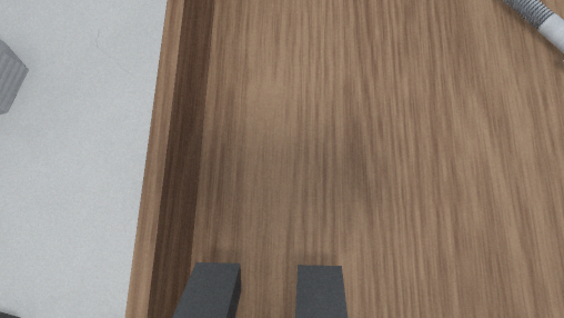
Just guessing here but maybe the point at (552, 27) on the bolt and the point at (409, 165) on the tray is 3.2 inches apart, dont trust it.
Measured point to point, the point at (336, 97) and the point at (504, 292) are 3.6 inches apart.
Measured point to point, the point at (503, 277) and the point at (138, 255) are 4.6 inches apart.
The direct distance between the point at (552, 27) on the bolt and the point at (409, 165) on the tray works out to 2.8 inches.
